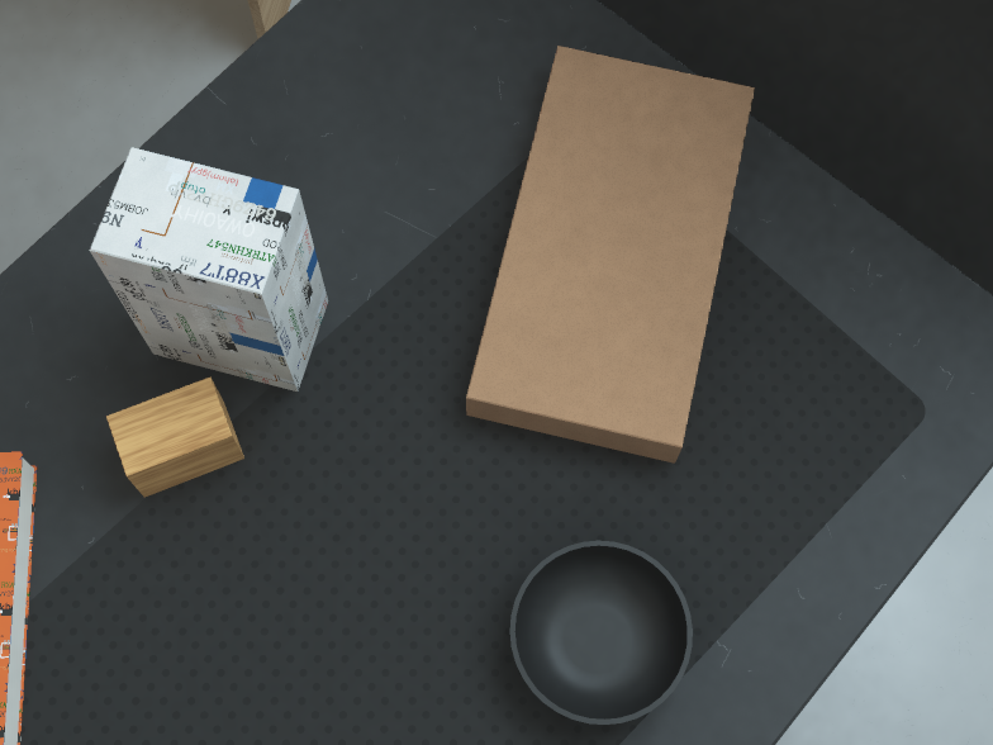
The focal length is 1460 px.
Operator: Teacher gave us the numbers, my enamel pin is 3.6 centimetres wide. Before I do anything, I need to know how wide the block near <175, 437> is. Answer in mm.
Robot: 65
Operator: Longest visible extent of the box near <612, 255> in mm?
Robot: 253
